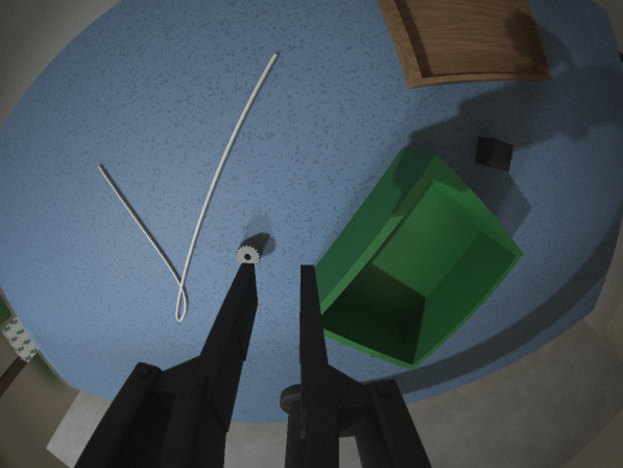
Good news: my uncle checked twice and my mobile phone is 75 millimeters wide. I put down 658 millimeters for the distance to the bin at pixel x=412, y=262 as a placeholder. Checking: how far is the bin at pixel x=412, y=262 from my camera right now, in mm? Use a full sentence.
The bin at pixel x=412, y=262 sits 245 millimeters from the camera.
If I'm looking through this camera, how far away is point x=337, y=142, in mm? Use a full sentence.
The depth of point x=337, y=142 is 203 millimeters.
